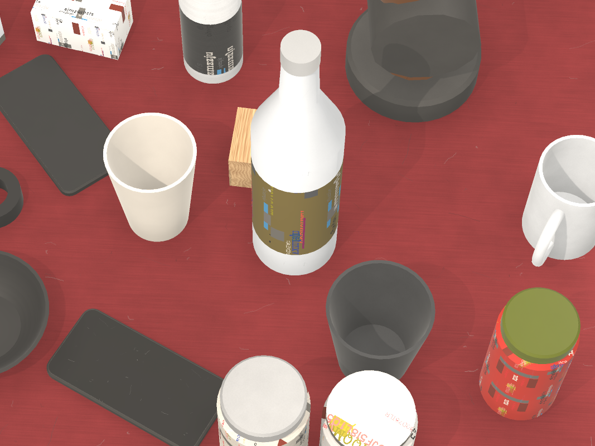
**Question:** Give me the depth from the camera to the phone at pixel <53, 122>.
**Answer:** 1.428 m

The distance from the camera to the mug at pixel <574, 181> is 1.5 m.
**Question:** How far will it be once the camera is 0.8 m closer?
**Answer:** 0.7 m

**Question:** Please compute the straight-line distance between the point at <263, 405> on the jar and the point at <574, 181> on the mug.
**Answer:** 0.434 m

